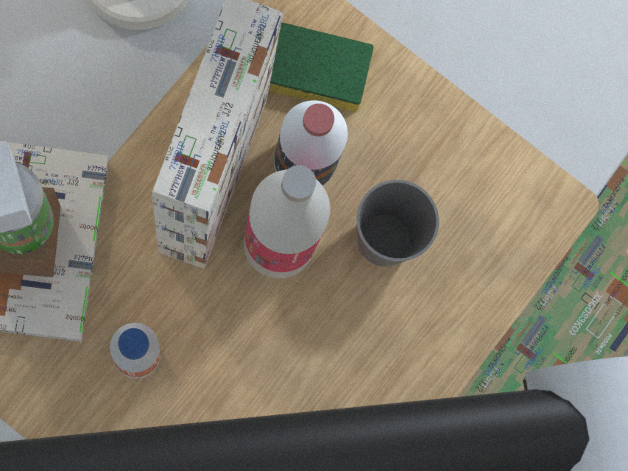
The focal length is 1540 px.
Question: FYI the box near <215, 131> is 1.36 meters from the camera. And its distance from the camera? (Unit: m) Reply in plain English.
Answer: The answer is 1.36 meters.

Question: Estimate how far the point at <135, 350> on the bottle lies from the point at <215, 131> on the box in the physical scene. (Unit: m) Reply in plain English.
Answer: 0.27 meters

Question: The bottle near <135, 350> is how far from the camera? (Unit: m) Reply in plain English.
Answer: 1.51 meters.

